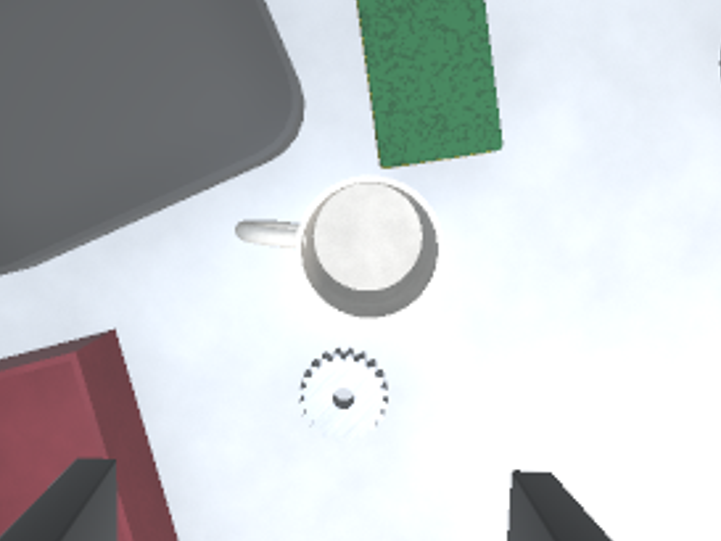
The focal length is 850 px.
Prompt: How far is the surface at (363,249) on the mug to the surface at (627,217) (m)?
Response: 0.16 metres

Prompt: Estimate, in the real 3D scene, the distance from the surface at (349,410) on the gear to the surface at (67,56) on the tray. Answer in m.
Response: 0.27 metres

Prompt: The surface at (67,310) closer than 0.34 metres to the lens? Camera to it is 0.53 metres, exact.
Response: Nope

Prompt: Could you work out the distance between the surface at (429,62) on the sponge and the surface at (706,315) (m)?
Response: 0.23 metres

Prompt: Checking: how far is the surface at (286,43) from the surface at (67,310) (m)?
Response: 0.21 metres

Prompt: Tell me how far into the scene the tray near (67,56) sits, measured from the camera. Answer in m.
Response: 0.51 metres

